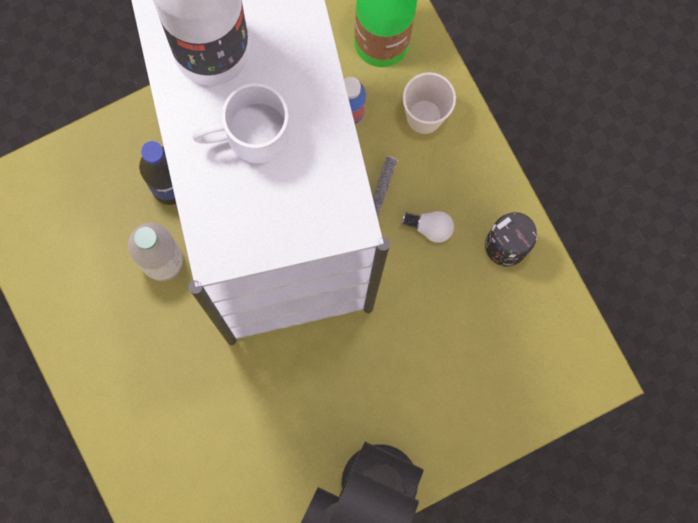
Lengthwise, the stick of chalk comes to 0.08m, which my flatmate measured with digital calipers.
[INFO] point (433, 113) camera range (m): 2.2
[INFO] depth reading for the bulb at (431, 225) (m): 2.13
